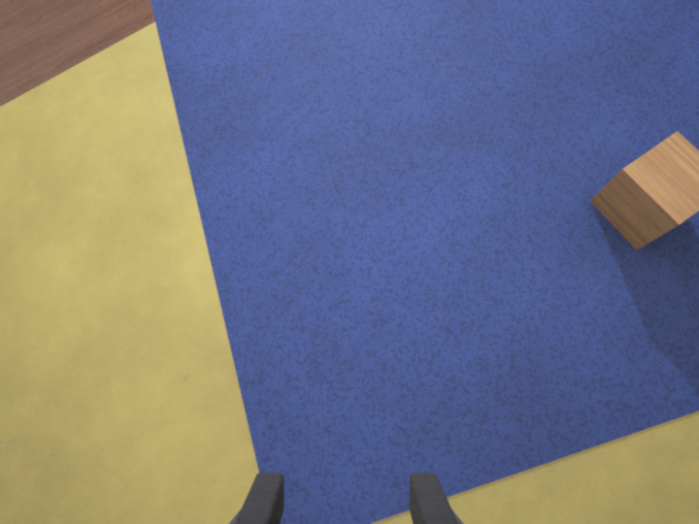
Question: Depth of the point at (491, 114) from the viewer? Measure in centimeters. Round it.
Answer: 26

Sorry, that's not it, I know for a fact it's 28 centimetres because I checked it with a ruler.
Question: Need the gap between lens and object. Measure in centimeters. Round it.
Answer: 28

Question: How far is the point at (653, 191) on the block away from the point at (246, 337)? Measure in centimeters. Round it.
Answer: 22

